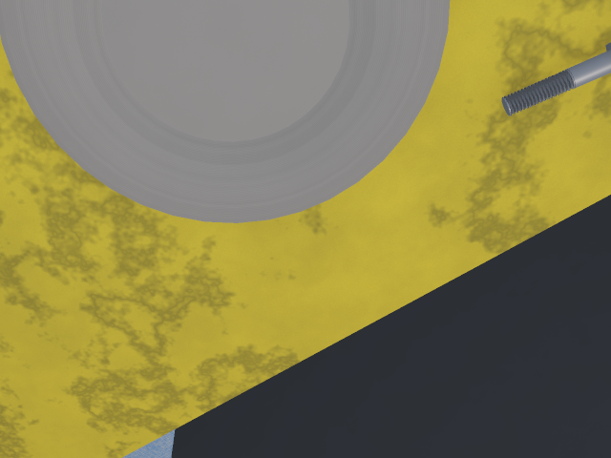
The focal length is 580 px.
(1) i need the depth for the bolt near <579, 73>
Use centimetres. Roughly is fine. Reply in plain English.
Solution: The range from the camera to the bolt near <579, 73> is 32 cm.
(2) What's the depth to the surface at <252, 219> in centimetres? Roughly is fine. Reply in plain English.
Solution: The surface at <252, 219> is at a depth of 36 cm.
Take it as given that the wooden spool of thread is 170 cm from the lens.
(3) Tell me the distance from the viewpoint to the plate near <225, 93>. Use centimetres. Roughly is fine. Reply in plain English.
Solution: The distance between the lens and the plate near <225, 93> is 33 cm.
